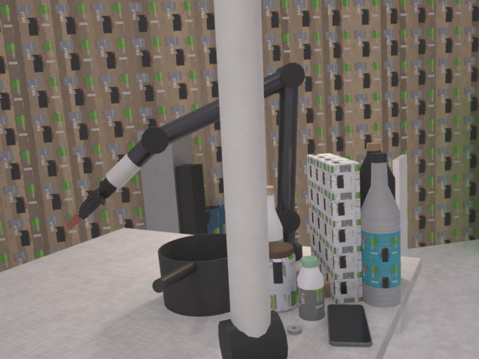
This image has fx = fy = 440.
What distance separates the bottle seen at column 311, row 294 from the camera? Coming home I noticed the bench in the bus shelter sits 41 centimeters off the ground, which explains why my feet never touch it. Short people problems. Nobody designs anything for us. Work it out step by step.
Real size: about 13.2 cm
Opposite edges: (309, 255), (312, 328)
Size in pixels = sqrt((312 - 309)^2 + (328 - 255)^2) = 73 px
Depth = focal length * real size / size in pixels = 440 * 13.2 / 73 = 79.6 cm
